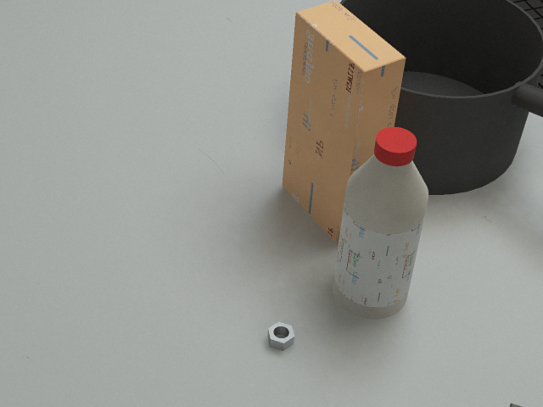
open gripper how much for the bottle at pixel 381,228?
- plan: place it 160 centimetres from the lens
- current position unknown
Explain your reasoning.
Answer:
Distance from the camera ~ 79.4 cm
Endpoints: (343, 215), (420, 230)
Span in pixels = sqrt((420 - 343)**2 + (230 - 215)**2) = 78 px
Focal length ~ 1030 px
True span = distance from the camera * span in pixels / focal length = 79.4 * 78 / 1030 = 6.0 cm
